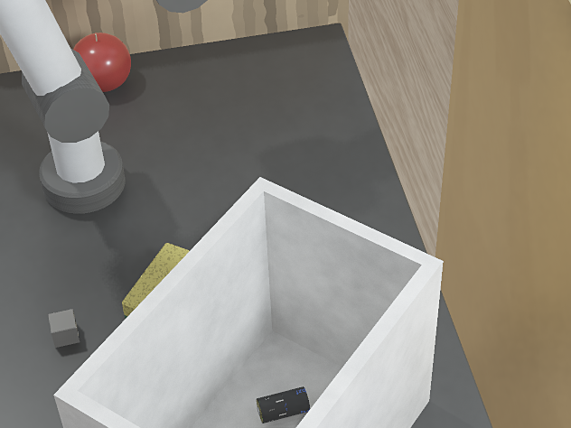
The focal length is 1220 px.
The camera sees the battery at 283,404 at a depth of 4 feet.
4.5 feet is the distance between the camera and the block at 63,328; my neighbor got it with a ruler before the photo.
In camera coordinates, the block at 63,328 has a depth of 4.5 feet.
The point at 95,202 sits 5 feet from the camera.
